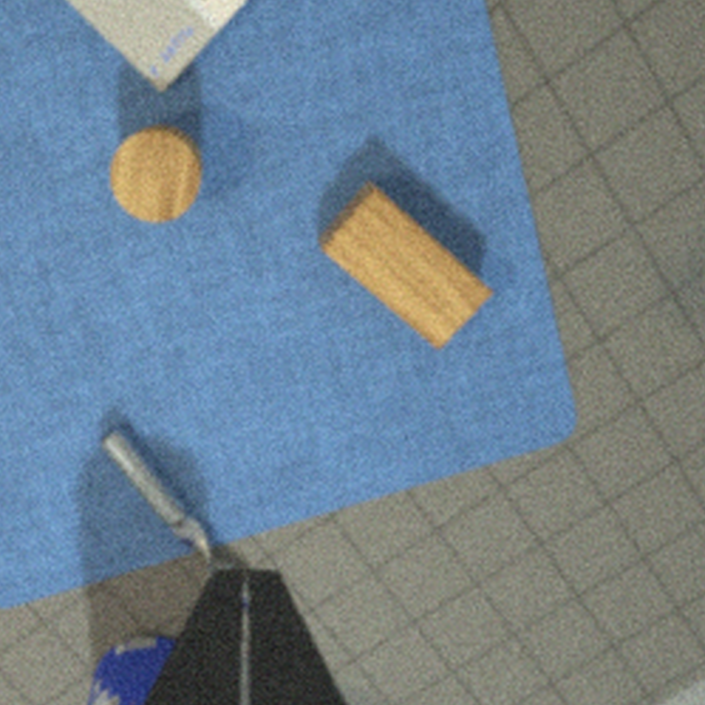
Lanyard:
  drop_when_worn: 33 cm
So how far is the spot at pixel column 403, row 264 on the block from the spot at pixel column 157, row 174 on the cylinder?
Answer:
9.7 cm
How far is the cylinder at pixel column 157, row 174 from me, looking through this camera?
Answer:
31.6 cm
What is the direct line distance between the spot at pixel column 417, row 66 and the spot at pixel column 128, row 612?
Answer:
26.2 cm
